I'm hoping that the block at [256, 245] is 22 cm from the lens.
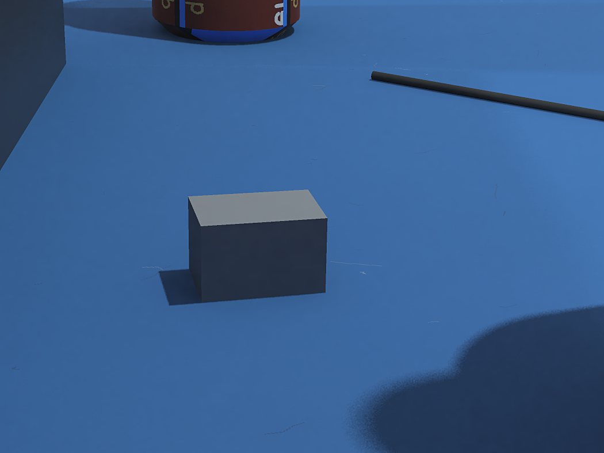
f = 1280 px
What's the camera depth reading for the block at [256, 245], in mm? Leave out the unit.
283
